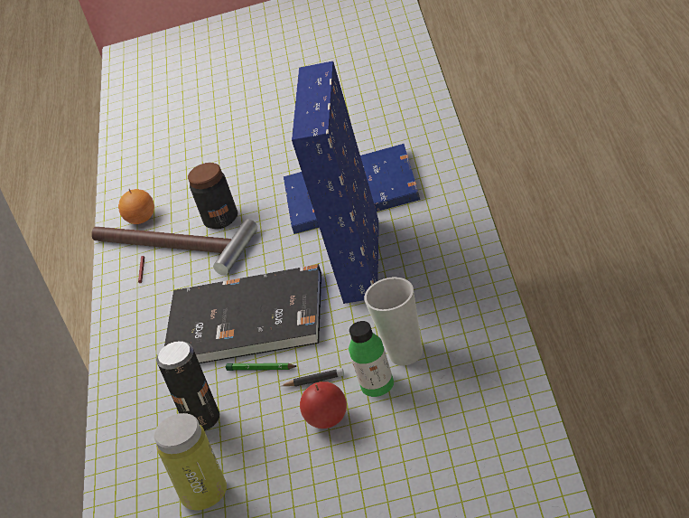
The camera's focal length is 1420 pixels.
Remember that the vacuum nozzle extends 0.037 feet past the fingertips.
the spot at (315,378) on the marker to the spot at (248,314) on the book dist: 0.6 feet
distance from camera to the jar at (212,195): 7.6 feet
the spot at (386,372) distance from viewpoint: 6.4 feet
